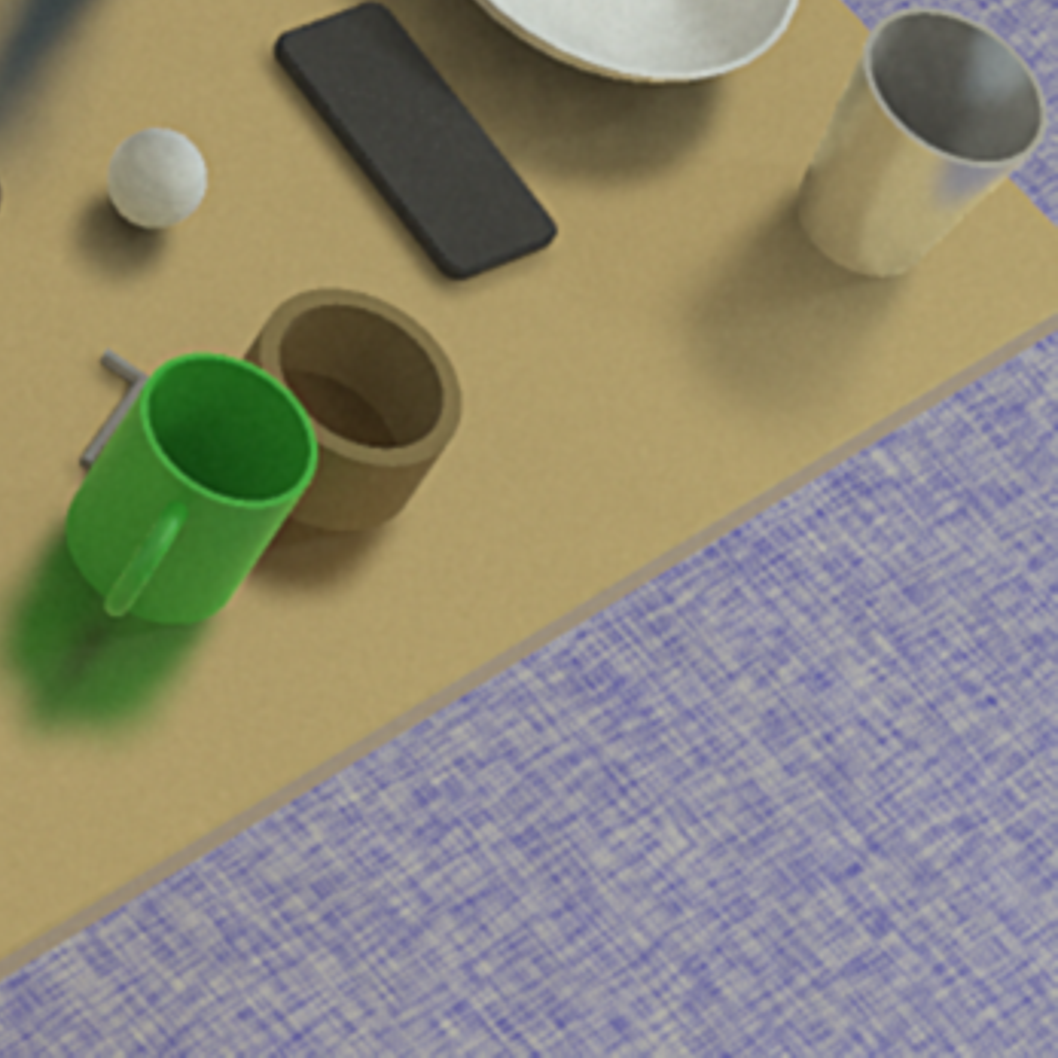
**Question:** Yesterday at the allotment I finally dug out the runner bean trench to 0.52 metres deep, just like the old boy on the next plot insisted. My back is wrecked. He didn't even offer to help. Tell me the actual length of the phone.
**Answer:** 0.14 metres

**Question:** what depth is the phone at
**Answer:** 3.87 metres

